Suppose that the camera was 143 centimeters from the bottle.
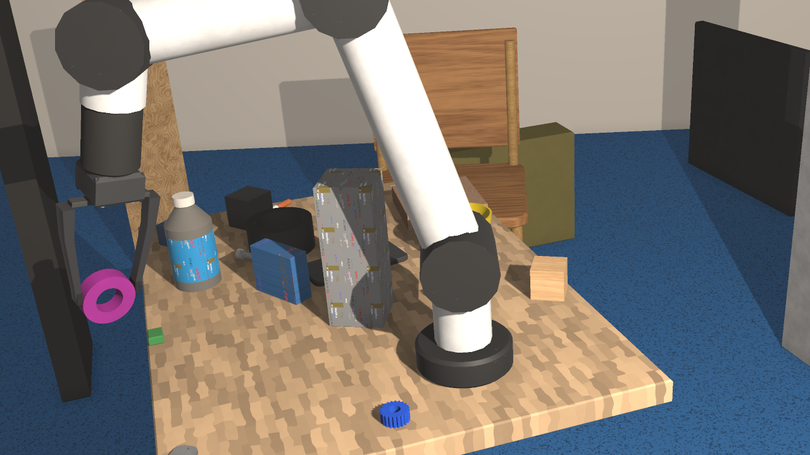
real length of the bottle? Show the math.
Depth = 143.0 cm (from the question)
Opposite edges: (182, 192), (200, 290)
Apparent span = sqrt((200 - 182)^2 + (290 - 192)^2) = 100 px
Focal length: about 920 px
Actual span = depth * apparent span / focal length = 143.0 * 100 / 920 = 15.5 cm
